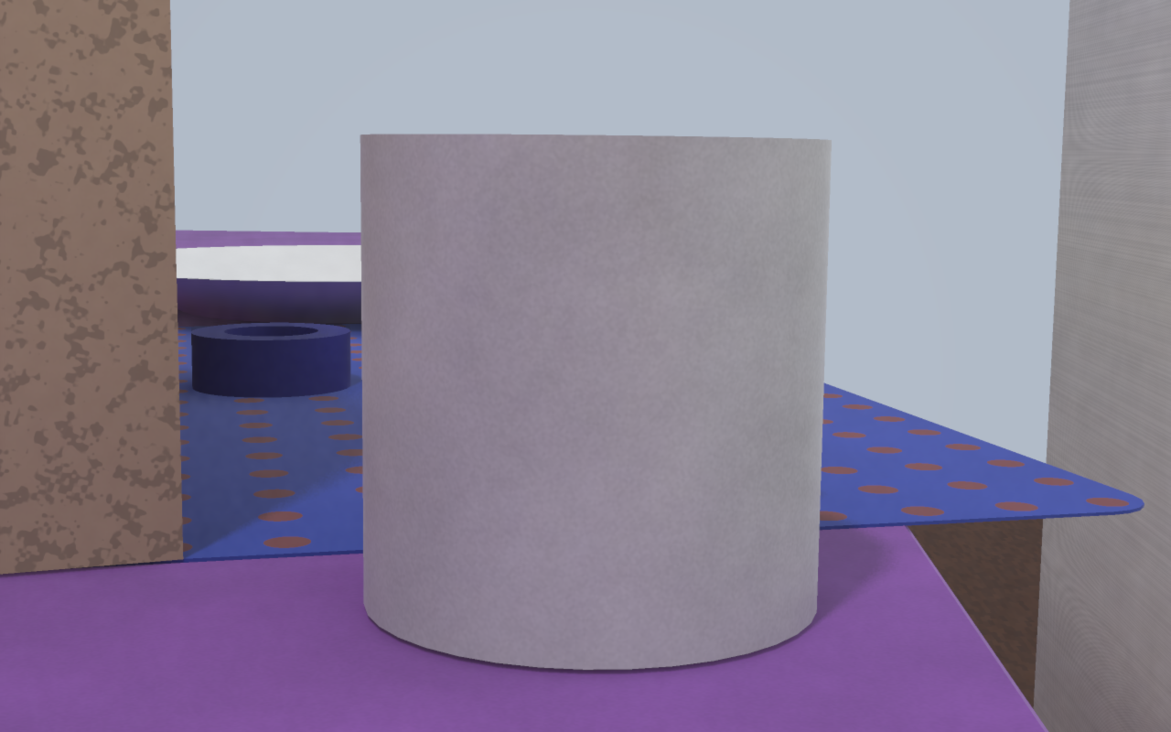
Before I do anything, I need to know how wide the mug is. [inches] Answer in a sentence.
My estimate is 3.1 inches.
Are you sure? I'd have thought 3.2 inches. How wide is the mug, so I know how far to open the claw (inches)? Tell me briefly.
Maybe 3.1 inches.
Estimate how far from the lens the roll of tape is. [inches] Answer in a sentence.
It's 20.3 inches away.
